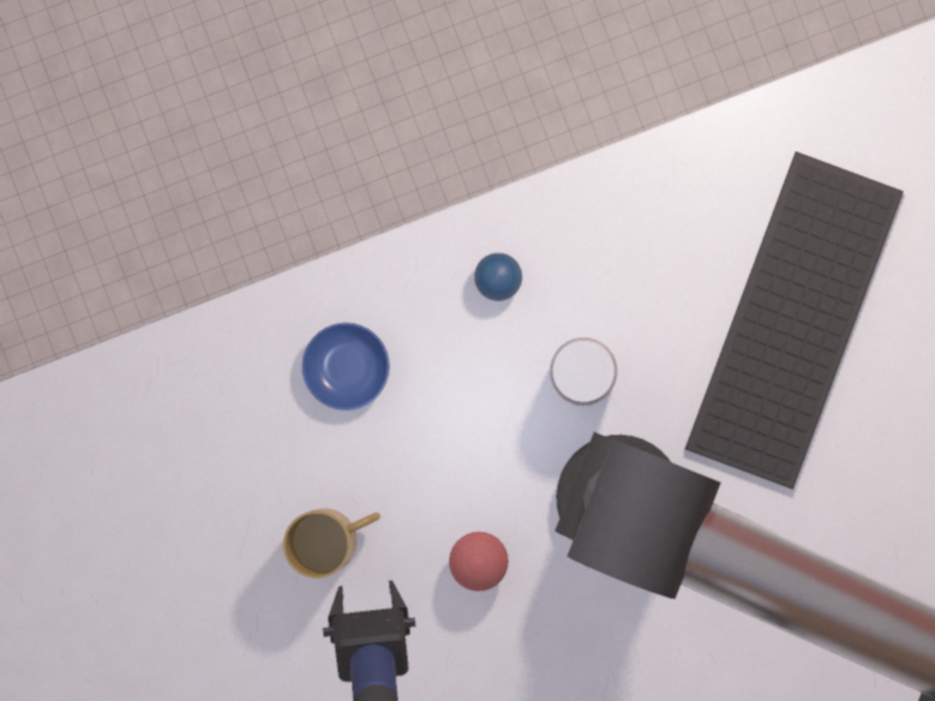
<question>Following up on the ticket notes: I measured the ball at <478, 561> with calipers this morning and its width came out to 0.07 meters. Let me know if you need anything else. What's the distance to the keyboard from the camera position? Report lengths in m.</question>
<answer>3.12</answer>
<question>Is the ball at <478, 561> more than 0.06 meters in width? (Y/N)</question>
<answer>Y</answer>
